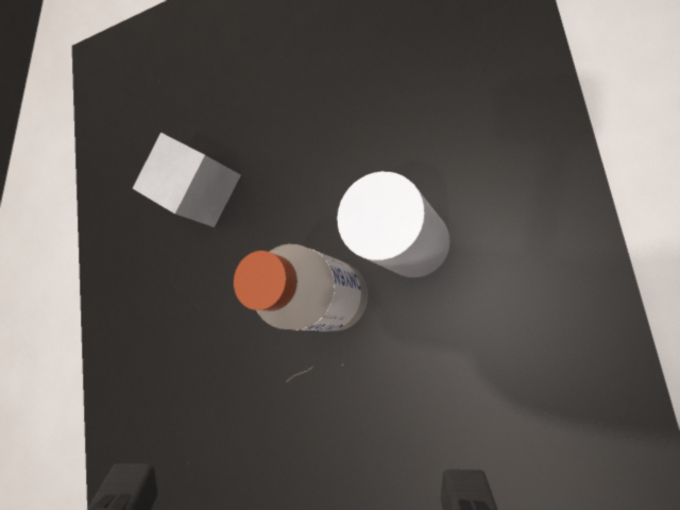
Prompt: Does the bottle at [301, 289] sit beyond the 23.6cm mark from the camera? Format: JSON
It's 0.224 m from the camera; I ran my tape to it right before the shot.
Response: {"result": false}

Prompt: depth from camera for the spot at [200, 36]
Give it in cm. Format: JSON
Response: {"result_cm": 36.9}

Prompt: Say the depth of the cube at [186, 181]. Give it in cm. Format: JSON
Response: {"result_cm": 30.2}

